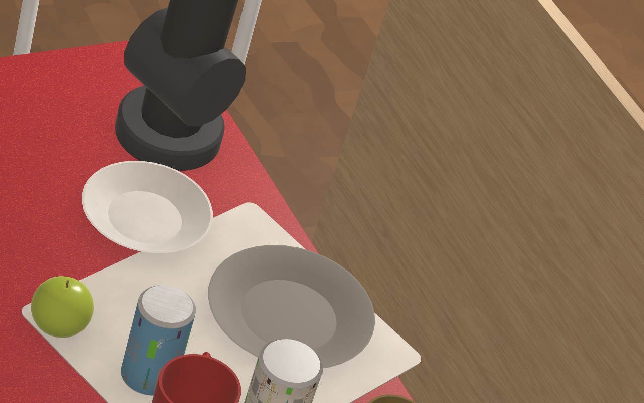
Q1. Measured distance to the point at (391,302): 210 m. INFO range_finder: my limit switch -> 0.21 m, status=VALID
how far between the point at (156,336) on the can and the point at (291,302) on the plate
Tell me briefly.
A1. Close to 0.27 m.

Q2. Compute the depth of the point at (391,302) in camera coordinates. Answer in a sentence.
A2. It looks closer to 3.29 m, so I'd double-check that 210 m.

